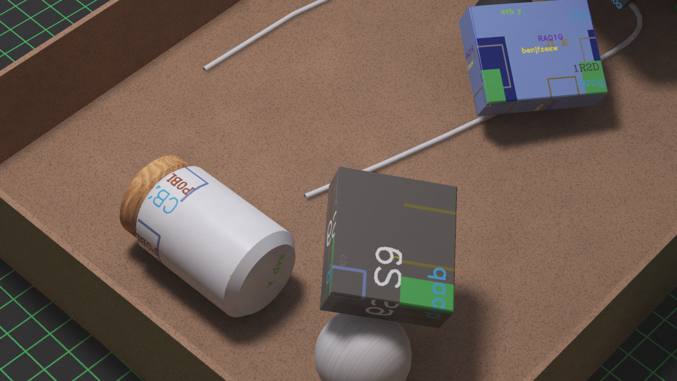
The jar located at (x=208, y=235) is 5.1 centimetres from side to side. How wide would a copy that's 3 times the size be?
15.3 centimetres
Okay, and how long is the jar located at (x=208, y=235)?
9.6 centimetres
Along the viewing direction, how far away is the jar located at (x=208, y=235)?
71 centimetres
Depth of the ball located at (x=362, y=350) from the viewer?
67.1 centimetres
